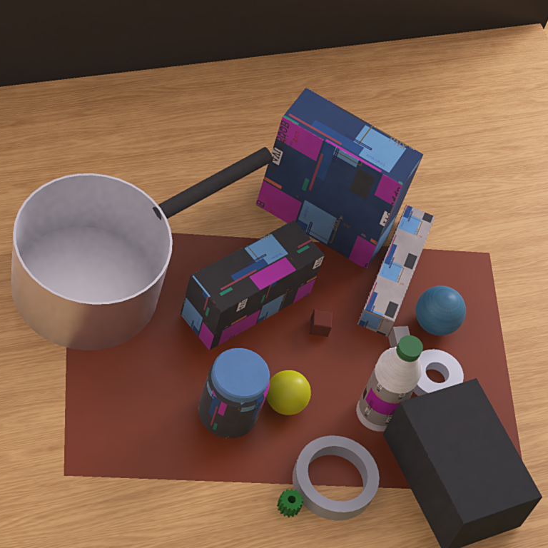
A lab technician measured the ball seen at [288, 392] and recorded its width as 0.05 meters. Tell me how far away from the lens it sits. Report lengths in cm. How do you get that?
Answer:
True size = 5.0 cm (from the question)
Edges: (267, 392), (310, 392)
Size in pixels = 310 − 267 = 43 px
Focal length ≈ 1590 px
Distance from the camera = focal length × true size ÷ size in pixels = 1590 × 5.0 ÷ 43 = 184.9 cm
